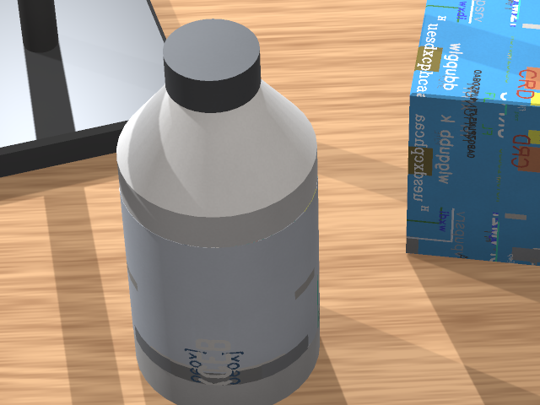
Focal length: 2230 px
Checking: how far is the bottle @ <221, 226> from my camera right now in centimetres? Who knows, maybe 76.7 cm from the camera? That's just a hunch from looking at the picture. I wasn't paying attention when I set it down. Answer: 69.5 cm
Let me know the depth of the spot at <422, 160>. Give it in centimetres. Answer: 77.6 cm
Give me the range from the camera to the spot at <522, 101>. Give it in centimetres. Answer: 75.2 cm
